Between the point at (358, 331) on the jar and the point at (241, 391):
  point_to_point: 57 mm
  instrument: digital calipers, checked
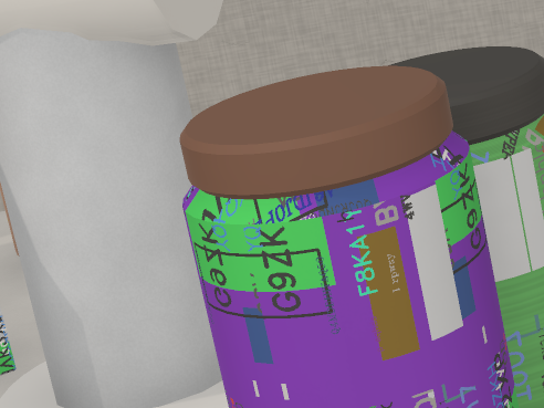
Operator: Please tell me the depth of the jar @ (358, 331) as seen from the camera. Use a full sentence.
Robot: The z-distance from the camera to the jar @ (358, 331) is 755 mm.
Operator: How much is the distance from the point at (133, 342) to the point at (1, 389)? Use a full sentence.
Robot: The Euclidean distance from the point at (133, 342) to the point at (1, 389) measures 226 mm.
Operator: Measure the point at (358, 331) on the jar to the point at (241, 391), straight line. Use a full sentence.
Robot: Between the point at (358, 331) on the jar and the point at (241, 391), the distance is 57 mm.
